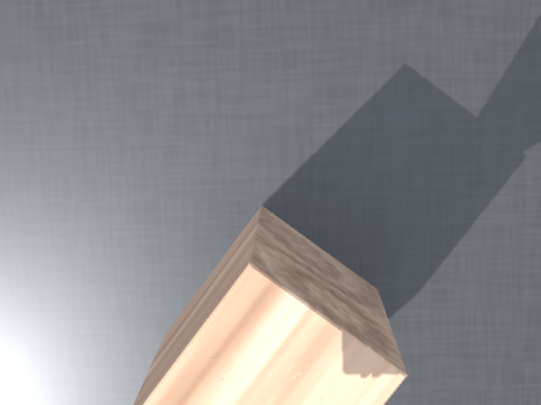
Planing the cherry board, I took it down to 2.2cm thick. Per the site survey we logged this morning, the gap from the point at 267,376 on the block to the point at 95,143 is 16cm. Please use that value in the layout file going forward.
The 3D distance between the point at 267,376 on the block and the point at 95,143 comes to 16cm.
